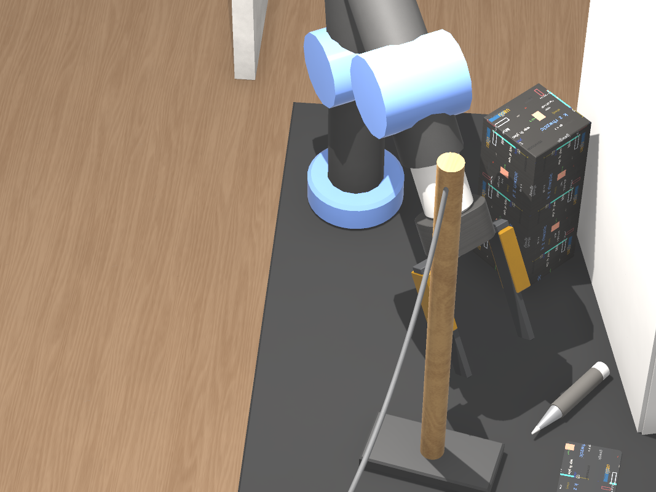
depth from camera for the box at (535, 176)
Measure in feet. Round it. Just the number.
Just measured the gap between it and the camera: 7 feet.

7

